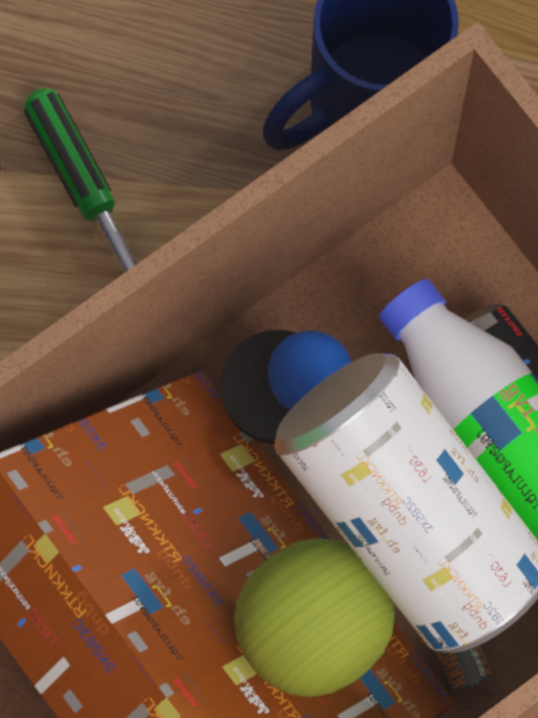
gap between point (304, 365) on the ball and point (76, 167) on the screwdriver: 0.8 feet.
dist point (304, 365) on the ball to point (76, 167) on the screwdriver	0.8 feet.
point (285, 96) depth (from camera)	6.2 feet.
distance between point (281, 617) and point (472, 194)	1.3 feet.
